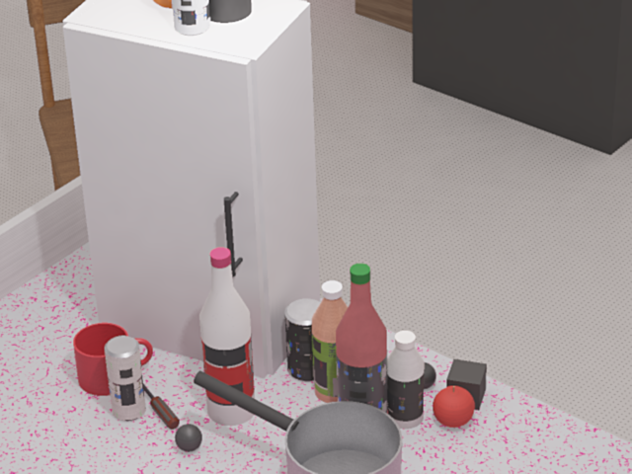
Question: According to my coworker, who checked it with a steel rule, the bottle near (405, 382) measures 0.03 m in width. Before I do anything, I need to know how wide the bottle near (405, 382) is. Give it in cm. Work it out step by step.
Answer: Real size = 3.0 cm (given)
No estimate is needed, so the answer is 3.0 cm.
